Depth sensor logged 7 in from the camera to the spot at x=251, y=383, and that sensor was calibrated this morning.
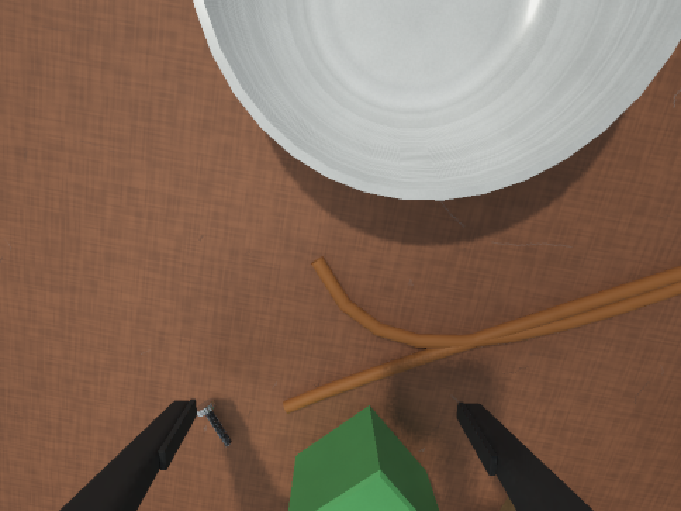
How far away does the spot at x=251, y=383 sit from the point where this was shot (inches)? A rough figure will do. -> According to the information above, 7 in.
